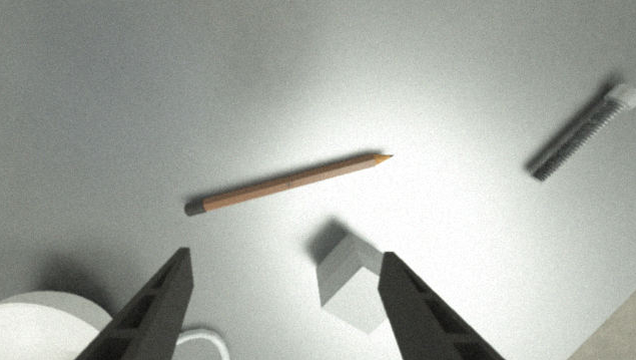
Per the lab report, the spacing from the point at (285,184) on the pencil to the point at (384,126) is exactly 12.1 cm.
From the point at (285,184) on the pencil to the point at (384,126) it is 12.1 cm.
